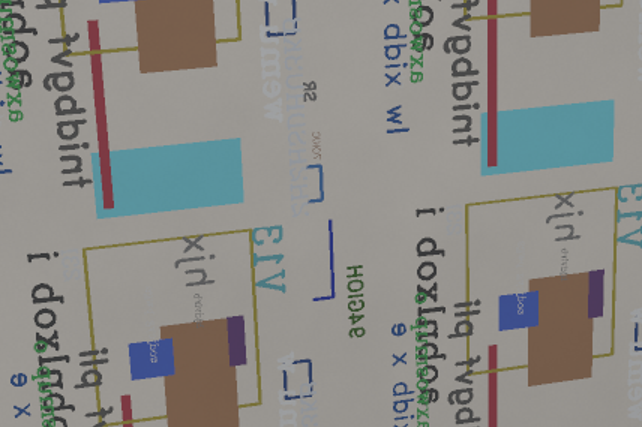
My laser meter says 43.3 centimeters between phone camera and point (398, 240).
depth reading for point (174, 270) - 42.3 centimeters
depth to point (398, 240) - 43.3 centimeters
